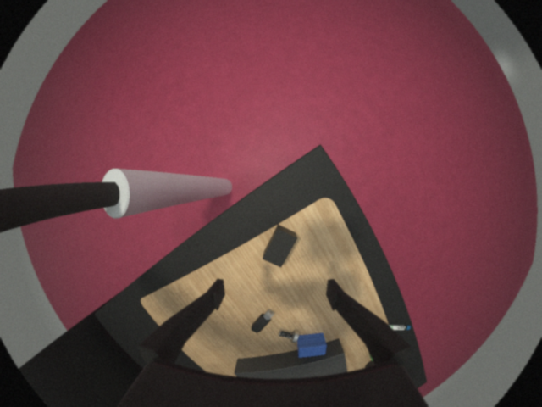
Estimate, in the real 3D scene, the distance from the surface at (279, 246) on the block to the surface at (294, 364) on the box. Approximately 24.1 cm.
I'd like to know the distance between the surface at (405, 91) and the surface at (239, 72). Approximately 111.6 cm.
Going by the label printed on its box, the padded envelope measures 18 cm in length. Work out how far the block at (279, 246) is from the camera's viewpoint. Approximately 23.6 cm.
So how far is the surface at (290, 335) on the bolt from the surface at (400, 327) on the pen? Approximately 24.3 cm.
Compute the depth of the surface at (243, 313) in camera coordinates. Approximately 28.3 cm.
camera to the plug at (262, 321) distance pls Approximately 26.7 cm.
